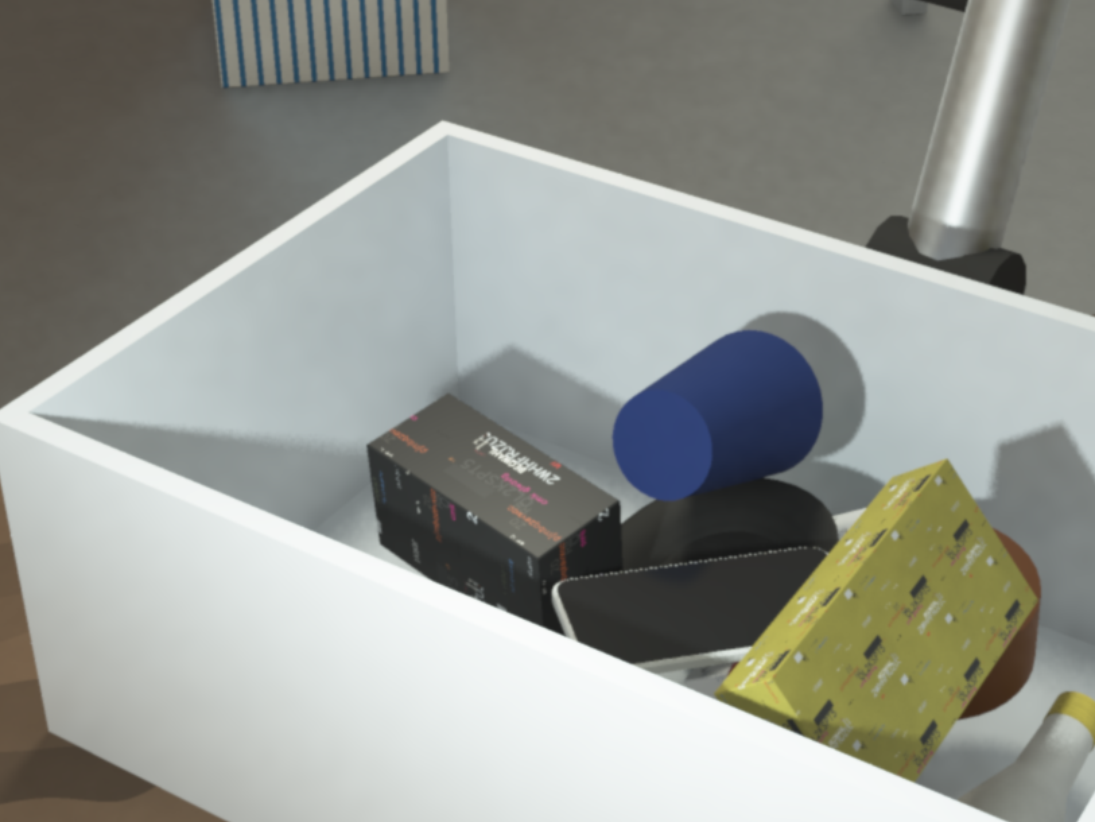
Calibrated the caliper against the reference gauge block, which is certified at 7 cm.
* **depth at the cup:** 111 cm
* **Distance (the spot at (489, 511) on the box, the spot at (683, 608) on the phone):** 12 cm
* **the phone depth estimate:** 105 cm
